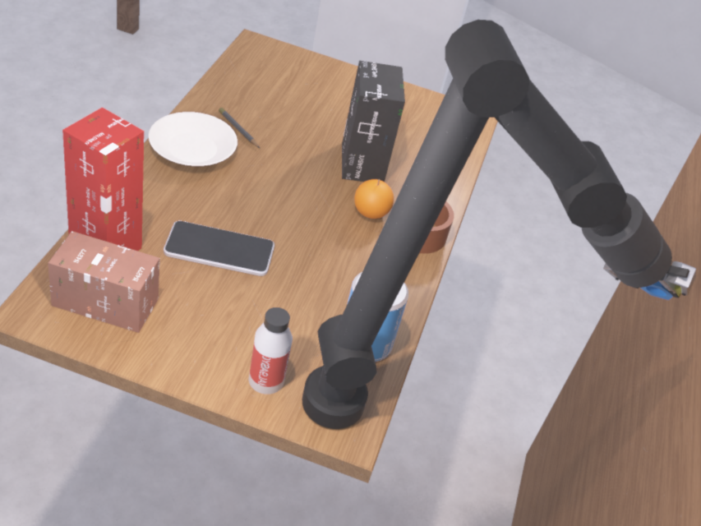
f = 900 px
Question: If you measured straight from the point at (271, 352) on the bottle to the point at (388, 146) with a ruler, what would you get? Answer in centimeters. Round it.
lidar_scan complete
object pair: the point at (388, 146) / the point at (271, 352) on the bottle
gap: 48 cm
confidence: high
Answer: The straight-line distance between the point at (271, 352) on the bottle and the point at (388, 146) is 48 cm.

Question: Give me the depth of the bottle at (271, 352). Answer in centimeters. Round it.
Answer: The bottle at (271, 352) has a depth from the camera of 109 cm.

